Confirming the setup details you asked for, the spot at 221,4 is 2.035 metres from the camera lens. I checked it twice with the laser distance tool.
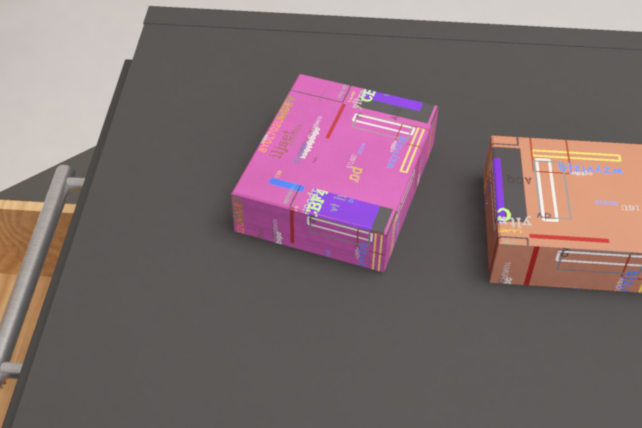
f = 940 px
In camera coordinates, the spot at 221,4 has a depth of 2.035 metres.
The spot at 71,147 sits 1.726 metres from the camera.
